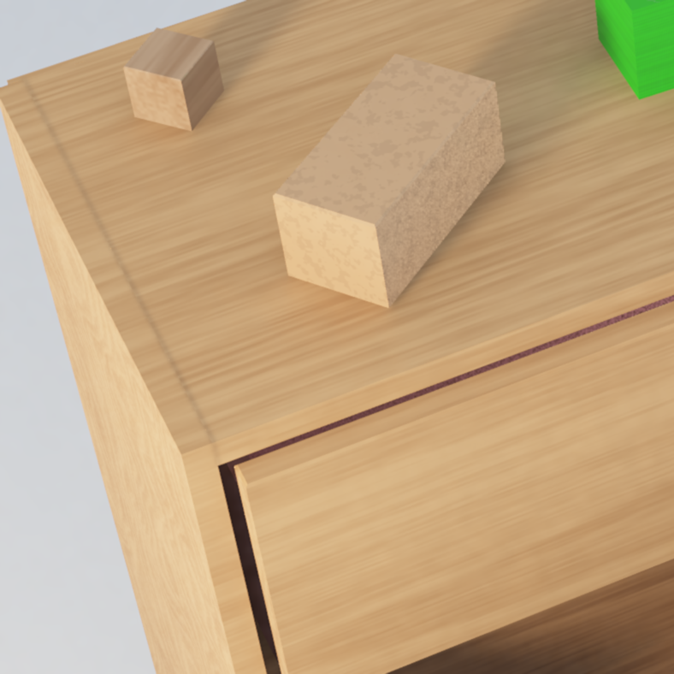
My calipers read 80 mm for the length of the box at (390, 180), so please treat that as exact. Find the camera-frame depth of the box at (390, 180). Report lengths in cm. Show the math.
Real size = 8.0 cm (from the question)
Opposite edges: (308, 280), (470, 75)
Size in the image = sqrt((470 - 308)^2 + (280 - 75)^2) = 261 px
Focal length: about 3040 px
Depth = focal length * real size / size in the image = 3040 * 8.0 / 261 = 93.2 cm
